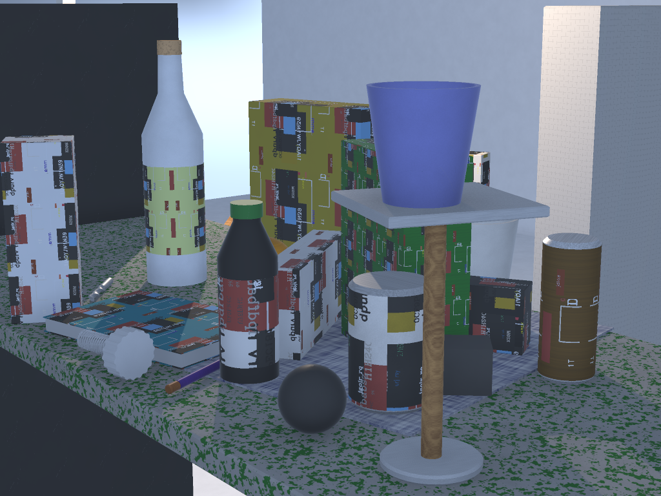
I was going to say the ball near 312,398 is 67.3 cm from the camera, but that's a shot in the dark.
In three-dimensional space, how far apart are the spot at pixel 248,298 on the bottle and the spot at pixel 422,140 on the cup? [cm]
31.3

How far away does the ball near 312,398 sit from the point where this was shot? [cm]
86.6

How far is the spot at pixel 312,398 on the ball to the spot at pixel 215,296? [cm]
47

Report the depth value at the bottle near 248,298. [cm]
98.9

